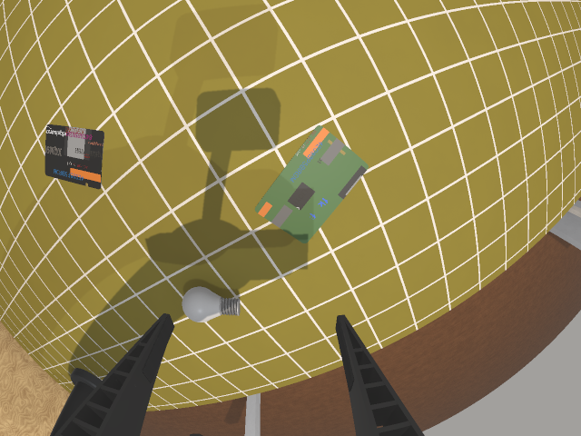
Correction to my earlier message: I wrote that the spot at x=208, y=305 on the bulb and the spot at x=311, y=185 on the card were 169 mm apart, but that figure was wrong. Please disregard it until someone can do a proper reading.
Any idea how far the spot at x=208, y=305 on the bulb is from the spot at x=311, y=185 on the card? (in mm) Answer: 135 mm
